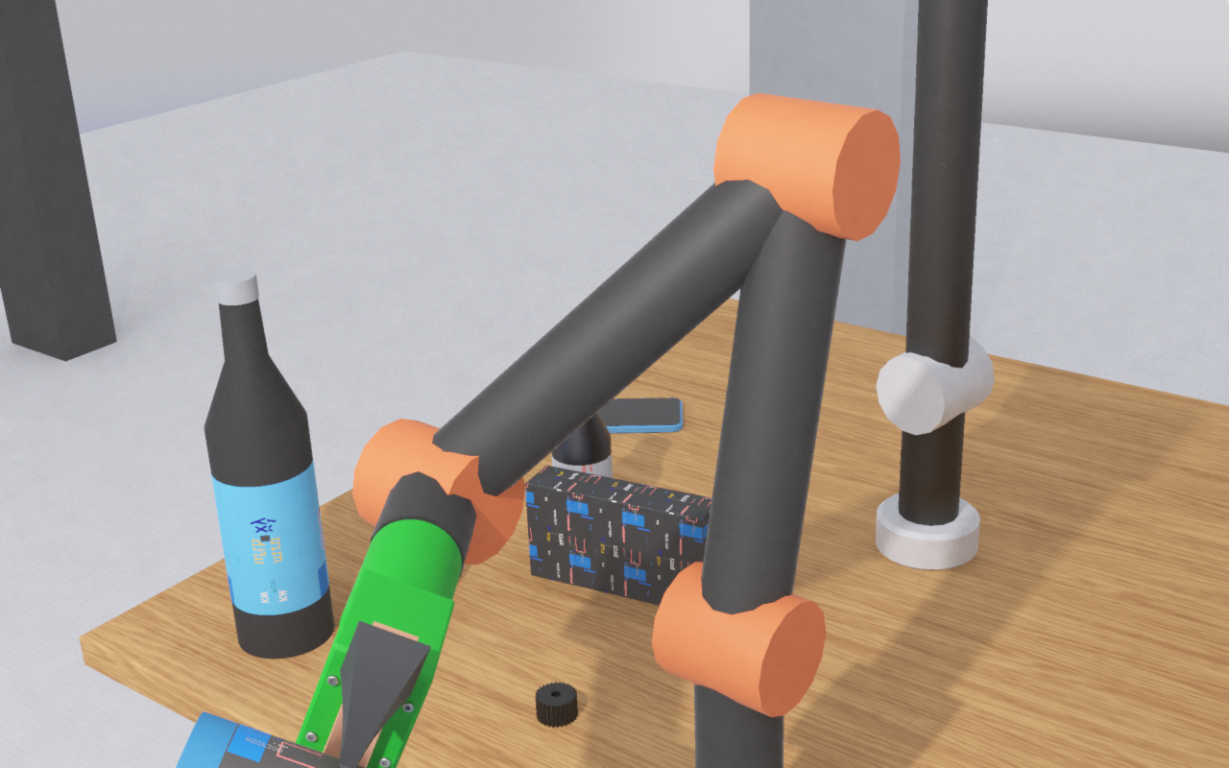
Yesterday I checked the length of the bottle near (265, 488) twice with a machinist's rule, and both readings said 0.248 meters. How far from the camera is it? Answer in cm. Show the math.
Real size = 24.8 cm (as stated)
Edges: (232, 270), (291, 656)
Size in pixels = √((291 − 232)² + (656 − 270)²) = 390 px
Focal length ≈ 1490 px
Distance from the camera = focal length × real size / size in pixels = 1490 × 24.8 / 390 = 94.7 cm
